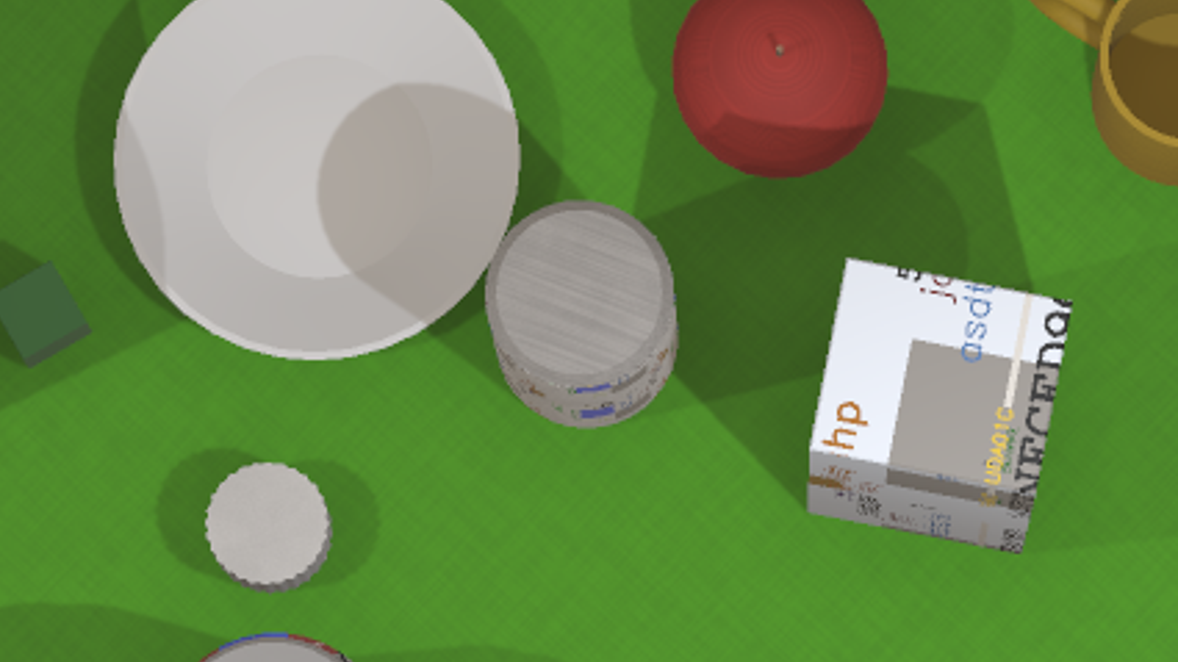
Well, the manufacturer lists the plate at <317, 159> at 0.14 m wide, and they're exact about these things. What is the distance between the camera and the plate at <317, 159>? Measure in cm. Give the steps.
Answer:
Real size = 14.0 cm, as given
Opposite edges: (176, 299), (458, 17)
Apparent size = sqrt((458 - 176)^2 + (299 - 17)^2) = 399 px
Focal length ≈ 8600 px
Distance from the camera = focal length * real size / apparent size = 8600 * 14.0 / 399 = 301.8 cm
